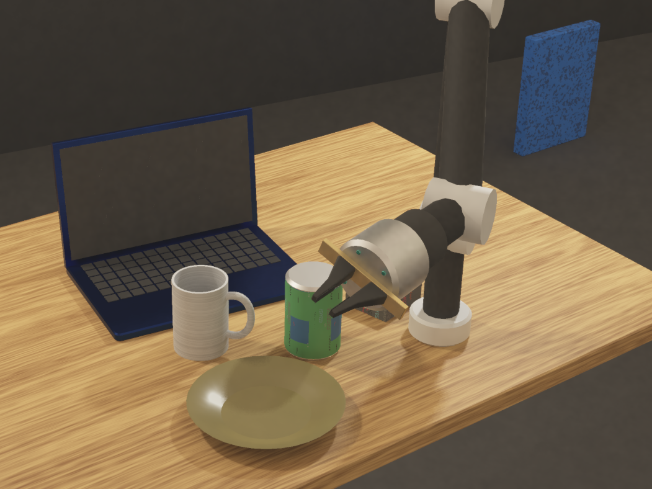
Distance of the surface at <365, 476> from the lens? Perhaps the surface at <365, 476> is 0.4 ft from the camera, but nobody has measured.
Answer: Roughly 9.3 ft.
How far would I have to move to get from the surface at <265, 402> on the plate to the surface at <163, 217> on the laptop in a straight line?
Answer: It's about 1.4 ft.
